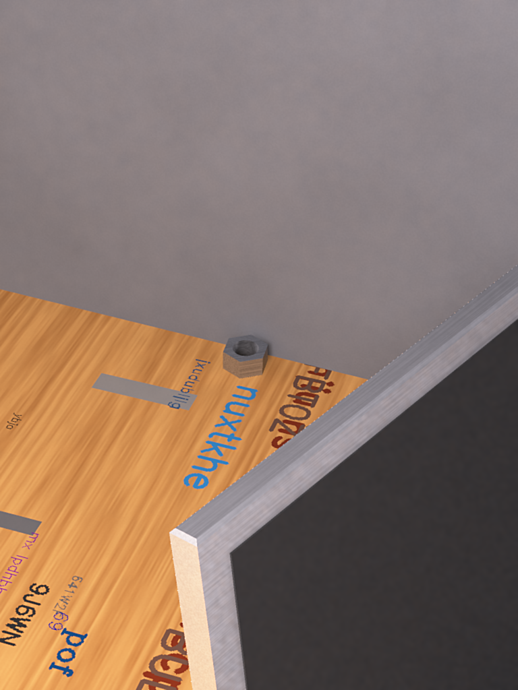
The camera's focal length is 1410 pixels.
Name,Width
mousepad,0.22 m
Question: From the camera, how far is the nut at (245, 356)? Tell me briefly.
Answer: That's 0.66 m.

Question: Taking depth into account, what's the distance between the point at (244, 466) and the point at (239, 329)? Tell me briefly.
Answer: It comes to 0.09 m.

